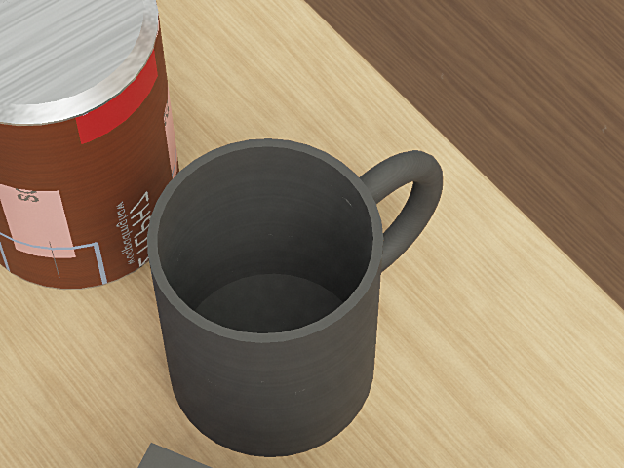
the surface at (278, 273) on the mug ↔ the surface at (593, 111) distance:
1027 millimeters
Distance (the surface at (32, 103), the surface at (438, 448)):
176 millimeters
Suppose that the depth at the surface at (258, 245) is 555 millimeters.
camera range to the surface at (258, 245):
555 millimeters
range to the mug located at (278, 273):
572 millimeters
